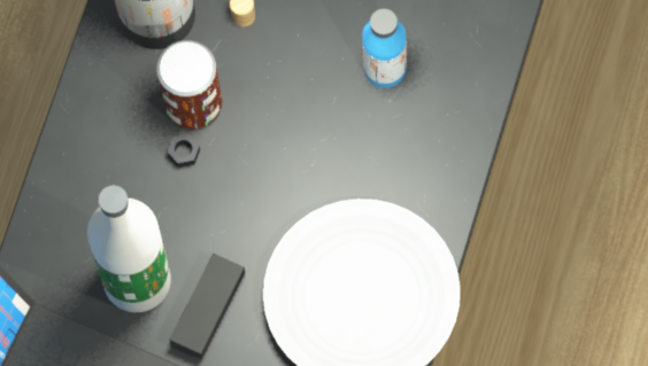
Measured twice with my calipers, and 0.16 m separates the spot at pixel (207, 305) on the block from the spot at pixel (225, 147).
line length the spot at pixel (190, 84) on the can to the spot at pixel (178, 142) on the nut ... 0.09 m
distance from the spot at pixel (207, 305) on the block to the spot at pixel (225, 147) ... 0.16 m
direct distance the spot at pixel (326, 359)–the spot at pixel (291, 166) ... 0.19 m
